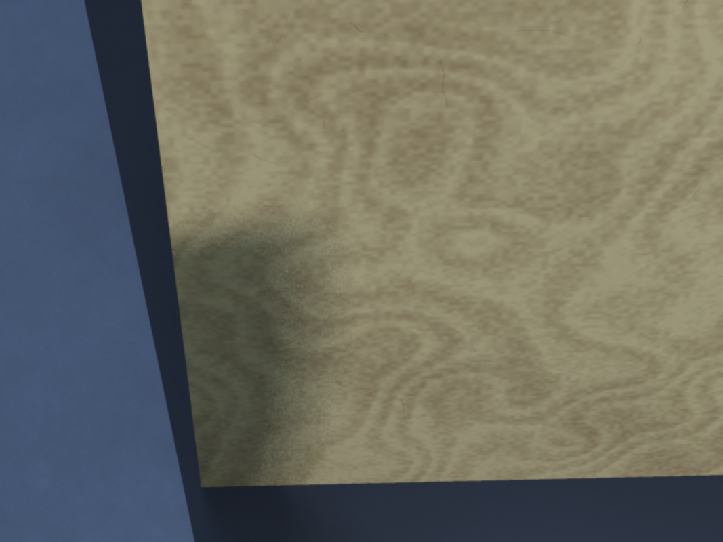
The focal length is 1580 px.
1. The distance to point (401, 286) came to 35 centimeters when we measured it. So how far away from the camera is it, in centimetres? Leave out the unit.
35
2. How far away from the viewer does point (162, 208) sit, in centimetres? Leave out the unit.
48.3
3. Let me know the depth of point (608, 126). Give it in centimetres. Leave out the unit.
30.4
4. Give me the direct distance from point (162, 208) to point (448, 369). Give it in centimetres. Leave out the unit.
13.6
